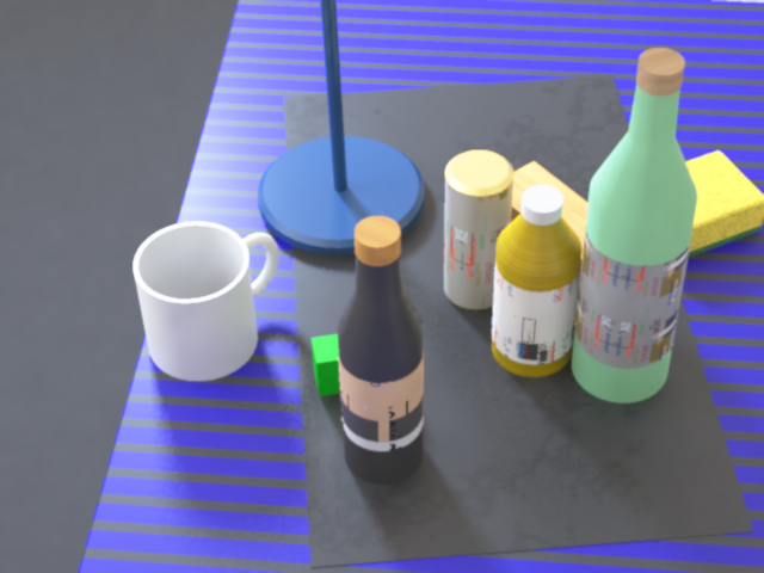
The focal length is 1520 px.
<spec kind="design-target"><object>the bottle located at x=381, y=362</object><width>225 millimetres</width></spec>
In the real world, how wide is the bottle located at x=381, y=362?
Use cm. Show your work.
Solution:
Depth ≈ 105.1 cm
Edge pixels: (338, 350), (423, 350)
Span in pixels = 423 - 338 = 85 px
Real span = depth · span in pixels / focal length = 105.1 · 85 / 1520 = 5.9 cm
